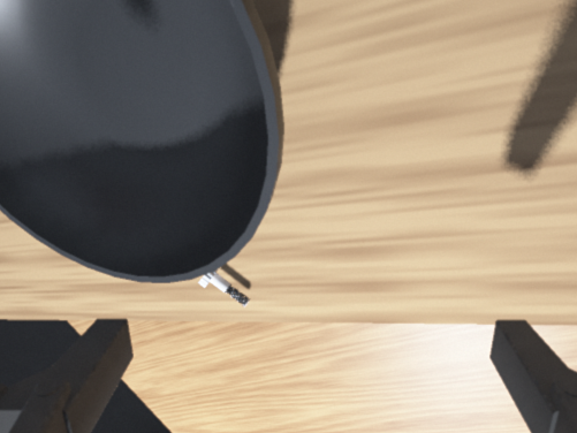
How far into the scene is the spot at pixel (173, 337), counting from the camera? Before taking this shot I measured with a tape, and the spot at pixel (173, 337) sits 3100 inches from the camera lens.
I think there's been a mix-up: it looks like 10.4 inches, not 3100 inches.
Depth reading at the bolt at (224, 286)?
8.3 inches.
